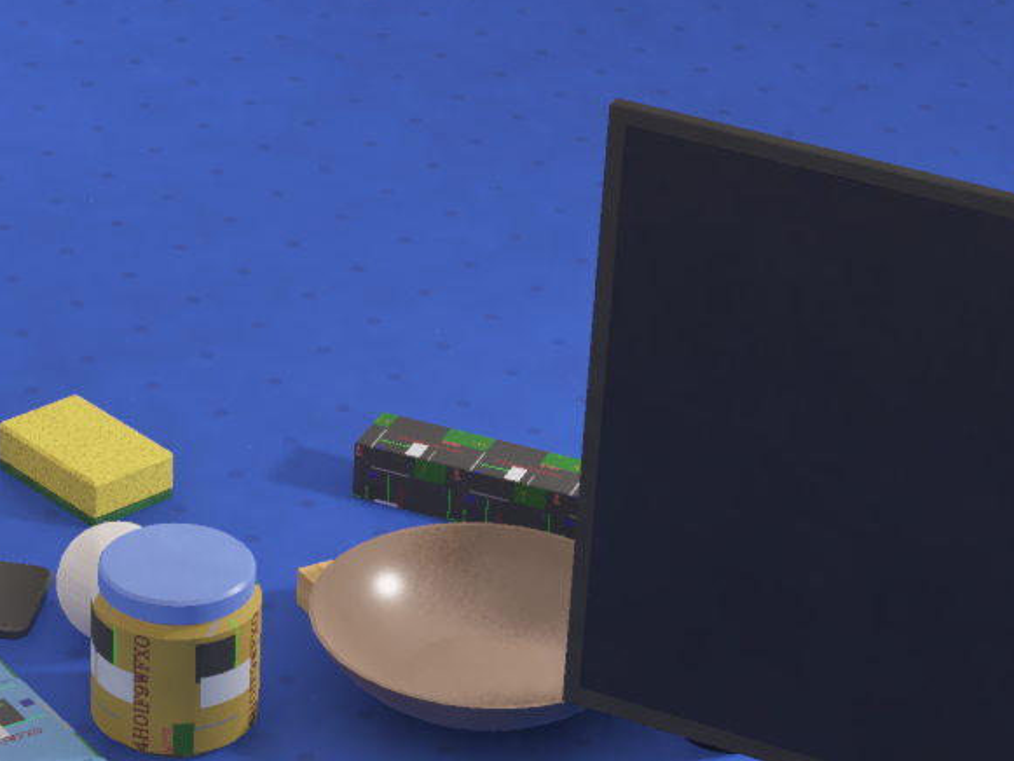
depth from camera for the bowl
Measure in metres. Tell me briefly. Depth: 2.13 m.
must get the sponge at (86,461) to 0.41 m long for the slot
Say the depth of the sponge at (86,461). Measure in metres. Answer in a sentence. Its depth is about 2.22 m.
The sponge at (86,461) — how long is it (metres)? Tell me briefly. Looks like 0.1 m.
